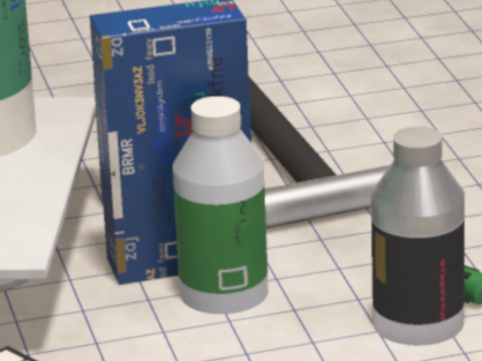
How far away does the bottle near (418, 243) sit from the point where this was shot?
4.9 feet, roughly.

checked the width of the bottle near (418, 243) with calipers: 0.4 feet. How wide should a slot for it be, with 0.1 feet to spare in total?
That comes to 0.5 feet.

